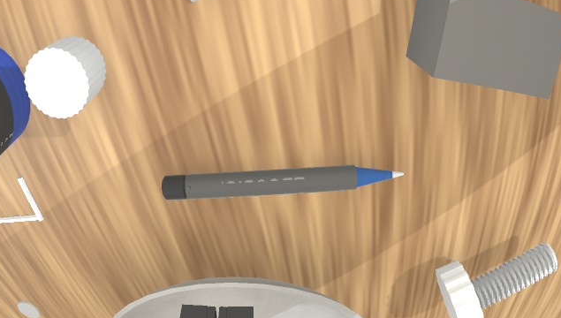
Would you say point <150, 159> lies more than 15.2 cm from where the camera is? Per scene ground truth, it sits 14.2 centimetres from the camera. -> no
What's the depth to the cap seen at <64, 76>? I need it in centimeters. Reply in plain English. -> Along the camera's viewing axis, the cap seen at <64, 76> is 10.6 cm out.
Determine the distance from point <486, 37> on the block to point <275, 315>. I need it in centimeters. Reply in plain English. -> The segment joining point <486, 37> on the block and point <275, 315> has a length of 16.3 cm.
